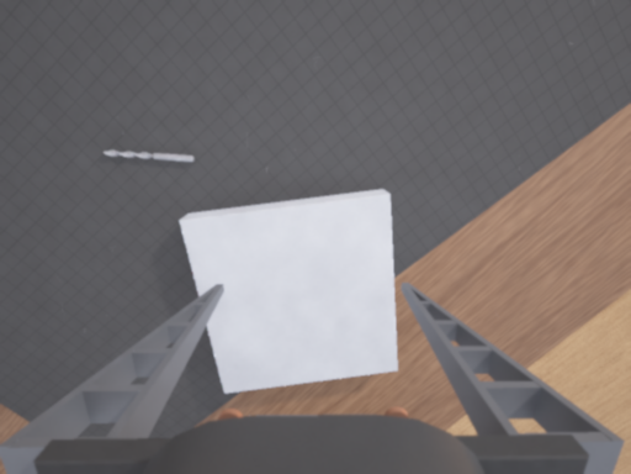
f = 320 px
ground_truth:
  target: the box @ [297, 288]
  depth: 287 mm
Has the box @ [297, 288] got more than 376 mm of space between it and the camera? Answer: No
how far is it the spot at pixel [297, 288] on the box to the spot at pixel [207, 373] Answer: About 150 mm
